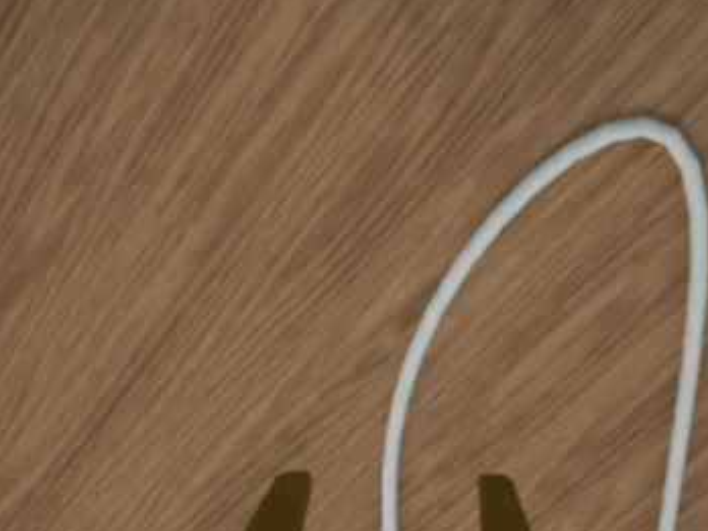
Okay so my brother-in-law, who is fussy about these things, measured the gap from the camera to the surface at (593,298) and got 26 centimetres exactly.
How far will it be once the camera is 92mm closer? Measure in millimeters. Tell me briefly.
That comes to 168mm.
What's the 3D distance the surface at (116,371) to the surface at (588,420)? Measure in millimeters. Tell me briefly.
The direct distance between the surface at (116,371) and the surface at (588,420) works out to 196mm.
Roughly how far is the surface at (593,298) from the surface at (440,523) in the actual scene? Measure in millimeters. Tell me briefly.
The distance from the surface at (593,298) to the surface at (440,523) is 131mm.
